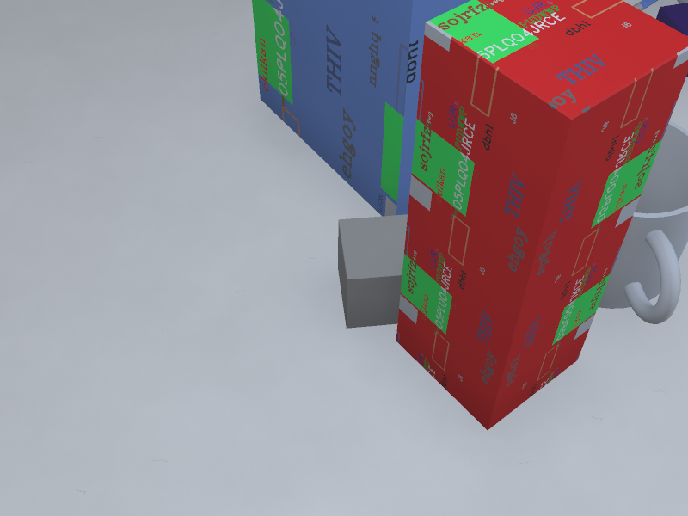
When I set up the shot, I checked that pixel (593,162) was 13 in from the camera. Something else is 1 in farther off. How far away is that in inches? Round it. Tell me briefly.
Going by the figure you gave, it's 14 in.

